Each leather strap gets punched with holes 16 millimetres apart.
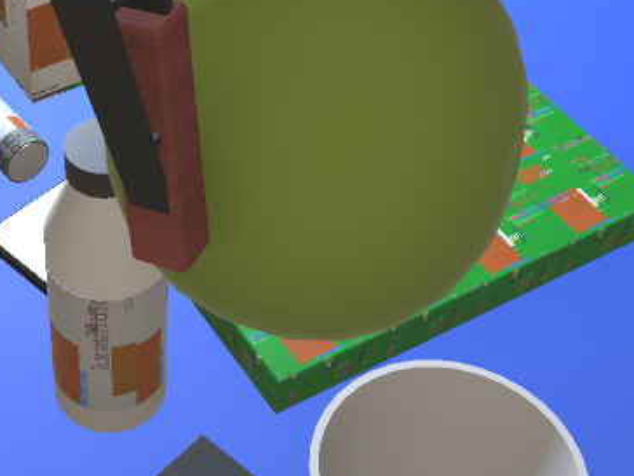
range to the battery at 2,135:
682 millimetres
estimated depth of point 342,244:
183 millimetres
